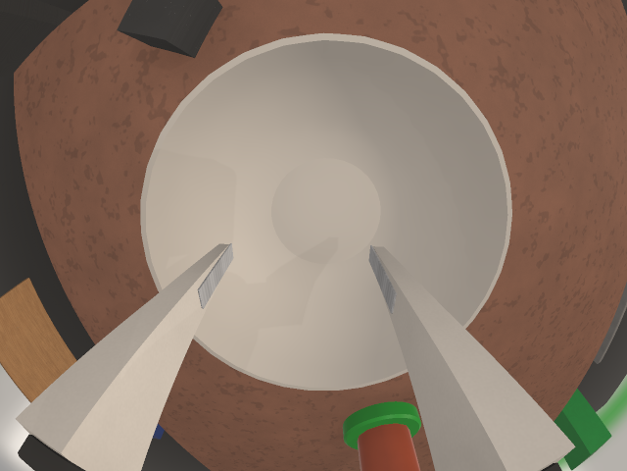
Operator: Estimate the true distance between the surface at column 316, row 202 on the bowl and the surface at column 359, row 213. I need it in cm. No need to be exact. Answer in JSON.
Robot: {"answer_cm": 3}
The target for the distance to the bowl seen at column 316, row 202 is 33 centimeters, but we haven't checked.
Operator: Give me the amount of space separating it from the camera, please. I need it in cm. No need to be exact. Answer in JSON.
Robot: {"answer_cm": 16}
